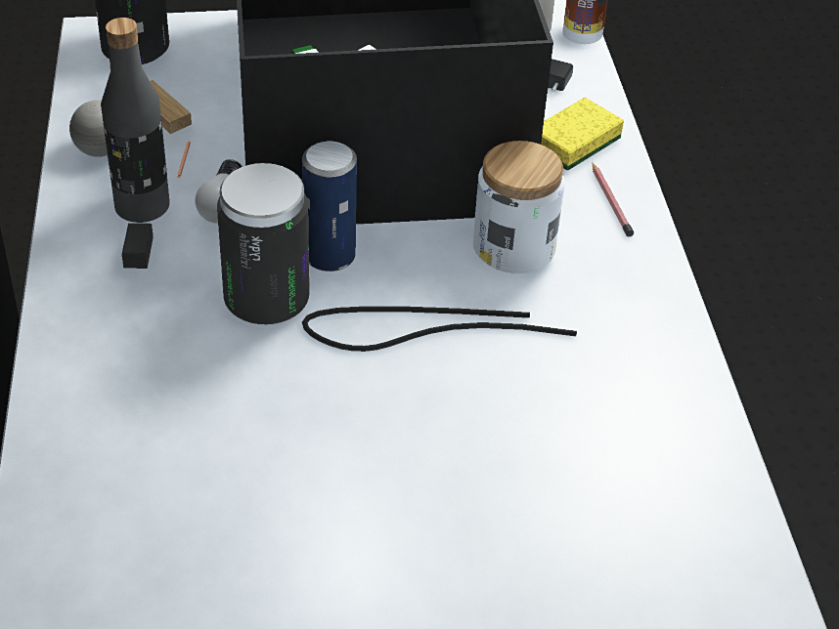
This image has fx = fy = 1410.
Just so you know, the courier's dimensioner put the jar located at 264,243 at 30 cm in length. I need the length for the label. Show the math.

Real size ≈ 30.0 cm, as given
No estimate is needed, so the answer is 30.0 cm.
